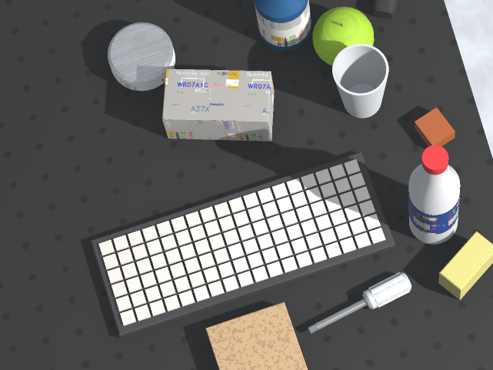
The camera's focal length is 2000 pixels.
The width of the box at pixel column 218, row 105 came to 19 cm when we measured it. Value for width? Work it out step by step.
True span = 19.0 cm, as given
No estimate is needed, so the answer is 19.0 cm.
